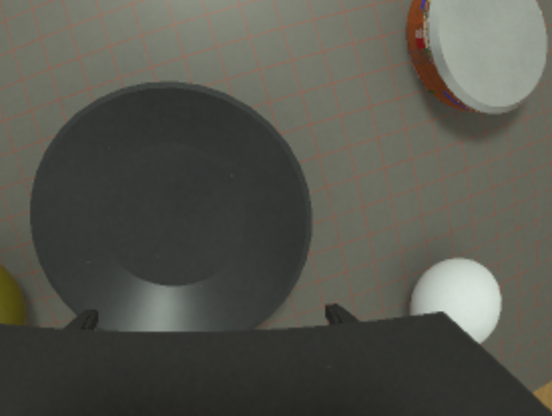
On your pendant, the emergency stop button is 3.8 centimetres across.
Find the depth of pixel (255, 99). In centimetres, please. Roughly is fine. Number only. 23
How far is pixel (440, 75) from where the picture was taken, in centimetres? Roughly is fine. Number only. 21
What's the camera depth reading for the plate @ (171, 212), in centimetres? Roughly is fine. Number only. 24
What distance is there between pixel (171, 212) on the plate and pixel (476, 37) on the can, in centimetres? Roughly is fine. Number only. 19
